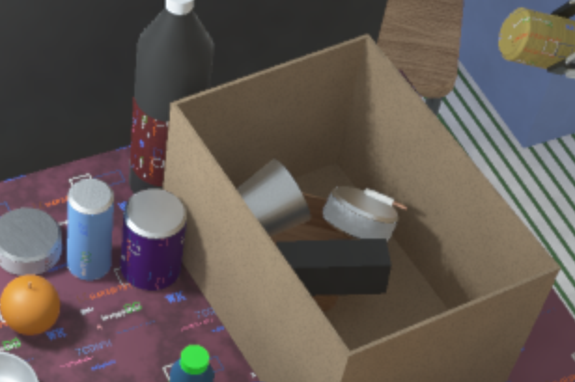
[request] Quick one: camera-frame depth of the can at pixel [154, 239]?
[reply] 166 cm
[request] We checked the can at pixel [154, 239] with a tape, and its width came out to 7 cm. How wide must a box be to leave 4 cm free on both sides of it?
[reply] 15 cm
